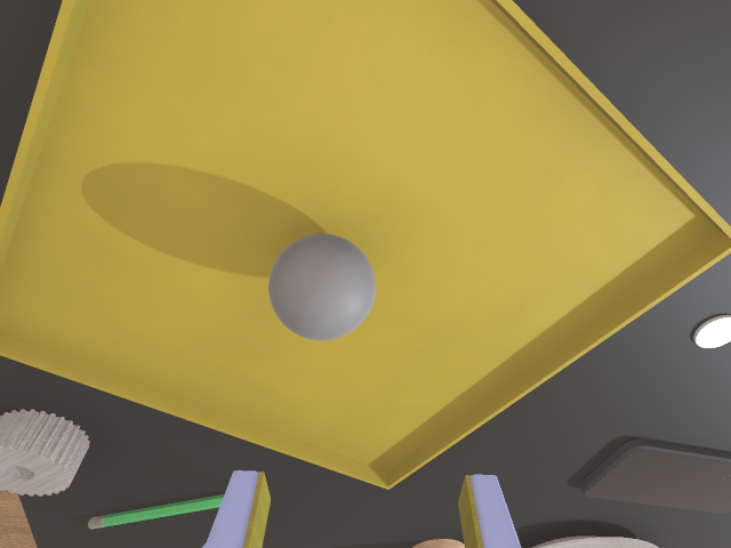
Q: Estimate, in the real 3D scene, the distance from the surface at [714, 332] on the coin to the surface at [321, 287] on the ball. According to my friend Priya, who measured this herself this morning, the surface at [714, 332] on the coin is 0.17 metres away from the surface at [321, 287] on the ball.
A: 0.17 metres.
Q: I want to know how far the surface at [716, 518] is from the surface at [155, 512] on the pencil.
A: 0.356 metres.
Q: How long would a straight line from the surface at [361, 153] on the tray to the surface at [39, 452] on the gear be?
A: 0.185 metres.
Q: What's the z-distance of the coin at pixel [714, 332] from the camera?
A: 0.184 metres.
